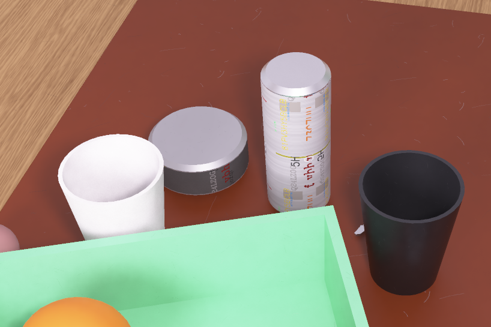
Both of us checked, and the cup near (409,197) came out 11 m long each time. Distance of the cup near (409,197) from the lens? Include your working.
11 m can't be right, so I'll go by the picture.
Actual size ~ 10.8 cm
Endpoints: (378, 285), (423, 151)
Size in the image = sqrt((423 - 378)**2 + (285 - 151)**2) = 141 px
Focal length ~ 930 px
Distance = focal length * actual size / size in the image = 930 * 10.8 / 141 = 71.2 cm
